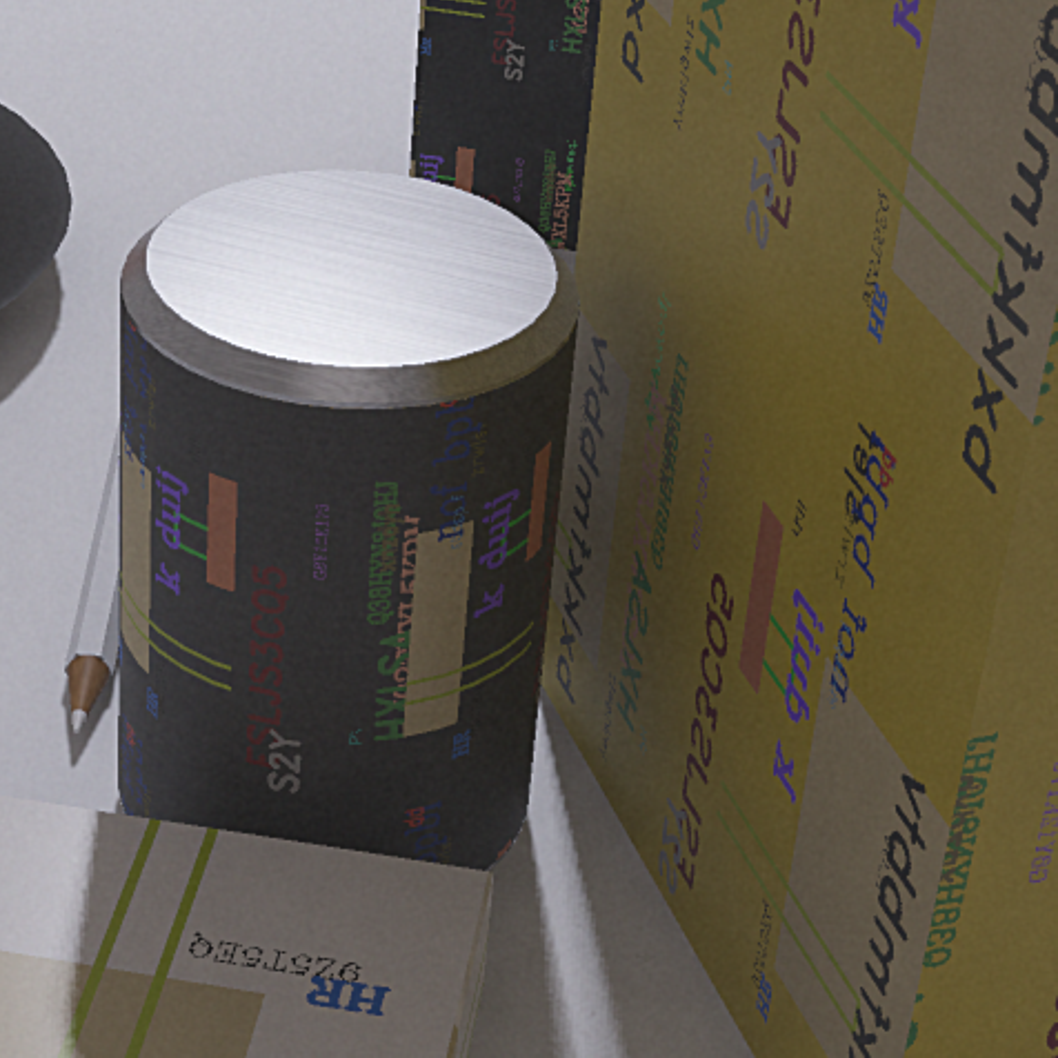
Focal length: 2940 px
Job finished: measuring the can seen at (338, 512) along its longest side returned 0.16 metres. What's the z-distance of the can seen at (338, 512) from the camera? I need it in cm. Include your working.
True size = 16.0 cm, as given
Endpoints: (293, 842), (362, 172)
Apparent size = √((362 - 293)² + (842 - 172)²) = 674 px
Distance = focal length × true size / apparent size = 2940 × 16.0 / 674 = 69.8 cm
